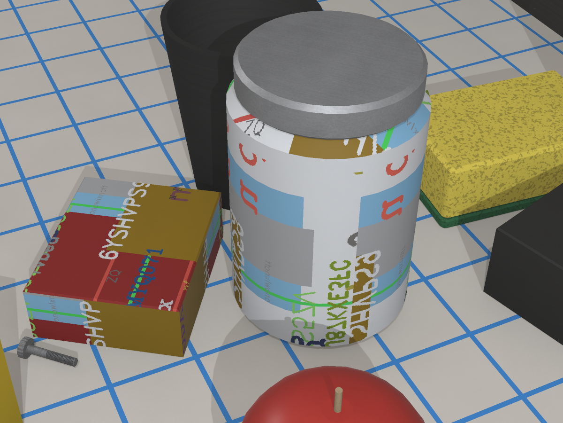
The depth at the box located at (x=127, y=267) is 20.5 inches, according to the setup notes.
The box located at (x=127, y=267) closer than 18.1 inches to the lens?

no

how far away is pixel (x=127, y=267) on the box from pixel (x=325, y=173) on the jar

approximately 5.6 inches

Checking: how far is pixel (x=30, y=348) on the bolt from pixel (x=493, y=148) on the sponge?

approximately 12 inches

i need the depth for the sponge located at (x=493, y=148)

approximately 23.3 inches

